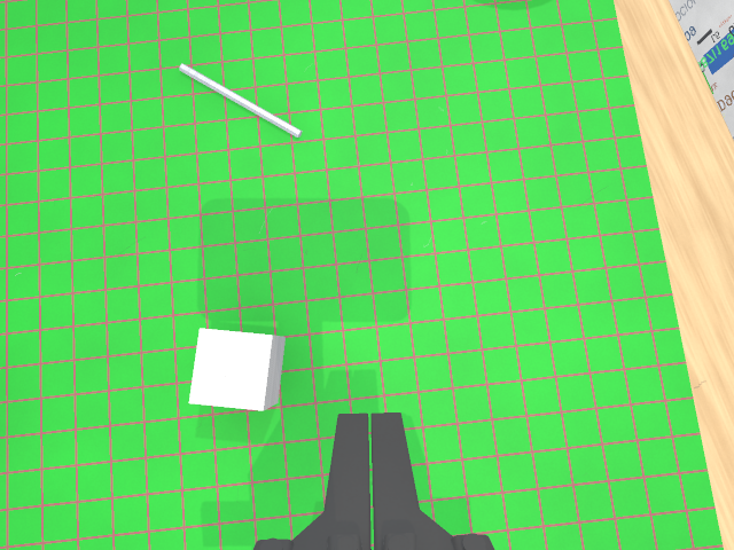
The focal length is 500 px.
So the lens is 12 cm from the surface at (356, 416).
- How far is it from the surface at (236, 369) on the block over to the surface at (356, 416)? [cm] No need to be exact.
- 5 cm
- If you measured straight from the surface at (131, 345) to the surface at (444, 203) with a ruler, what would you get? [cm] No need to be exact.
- 13 cm
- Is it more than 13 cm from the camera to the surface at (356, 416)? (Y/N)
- N
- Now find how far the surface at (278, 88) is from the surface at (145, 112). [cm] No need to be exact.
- 5 cm
